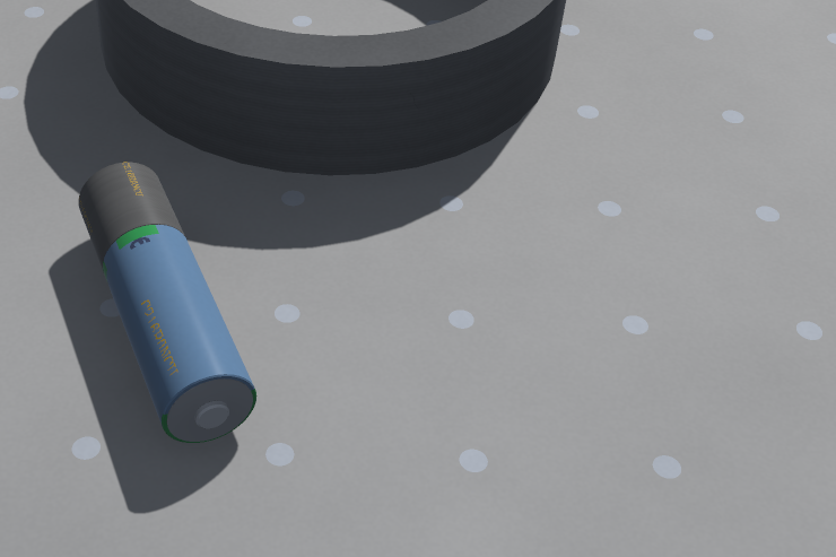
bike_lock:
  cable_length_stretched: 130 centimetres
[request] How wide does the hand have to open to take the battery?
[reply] about 1.4 centimetres
